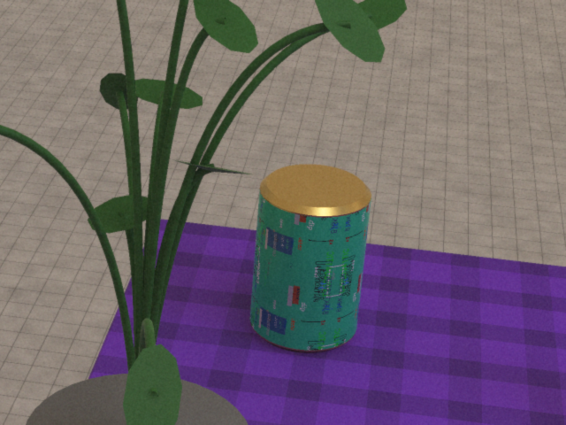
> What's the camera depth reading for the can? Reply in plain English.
The distance between the lens and the can is 95.8 cm.
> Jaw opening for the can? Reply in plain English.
Width-wise, the can comes in at 7.2 cm.
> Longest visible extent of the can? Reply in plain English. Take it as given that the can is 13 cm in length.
The span of the can along its longest direction is 13 cm.
